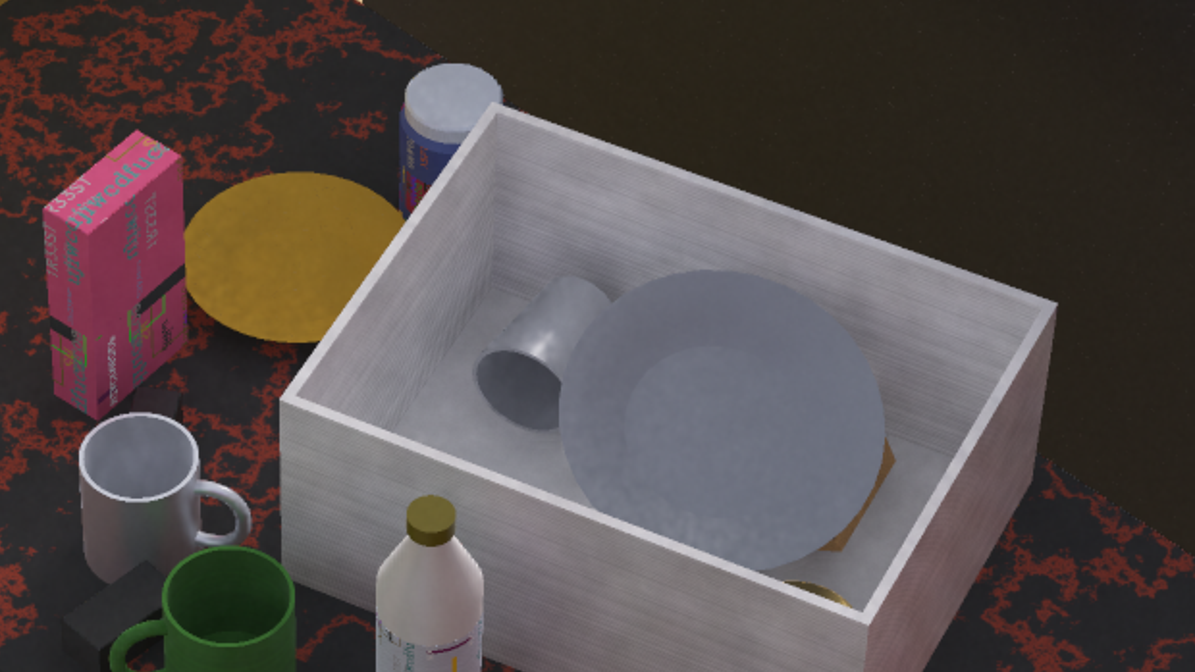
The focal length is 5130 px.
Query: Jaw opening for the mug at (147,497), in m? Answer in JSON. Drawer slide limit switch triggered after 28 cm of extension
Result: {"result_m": 0.09}
